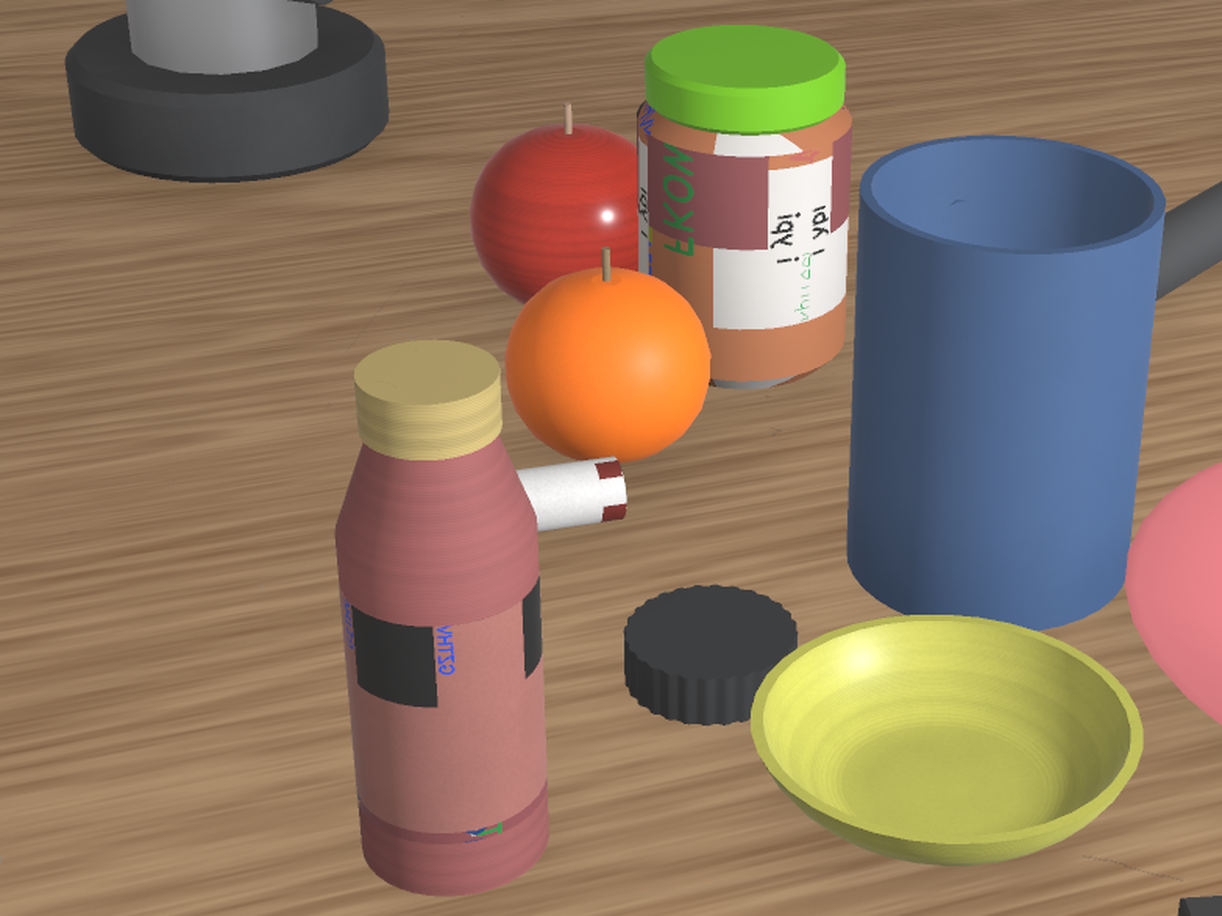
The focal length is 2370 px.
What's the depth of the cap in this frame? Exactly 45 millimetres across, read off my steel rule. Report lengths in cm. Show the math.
Real span = 4.5 cm (given)
Edge pixels: (625, 655), (785, 655)
Span in pixels = 785 - 625 = 160 px
Depth = focal length · real span / span in pixels = 2370 · 4.5 / 160 = 66.7 cm
